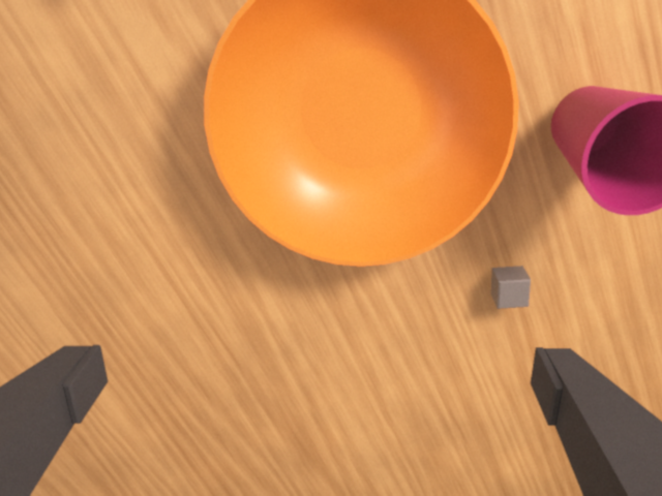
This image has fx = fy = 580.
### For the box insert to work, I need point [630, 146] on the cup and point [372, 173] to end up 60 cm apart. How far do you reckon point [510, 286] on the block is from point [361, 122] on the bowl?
The direct distance between point [510, 286] on the block and point [361, 122] on the bowl works out to 16.3 cm.

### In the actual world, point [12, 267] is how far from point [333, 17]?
Taking depth into account, point [12, 267] and point [333, 17] are 30.2 cm apart.

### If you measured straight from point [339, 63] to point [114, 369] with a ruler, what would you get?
The segment joining point [339, 63] and point [114, 369] has a length of 31 cm.

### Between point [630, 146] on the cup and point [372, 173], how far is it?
The distance from point [630, 146] on the cup to point [372, 173] is 17.3 cm.

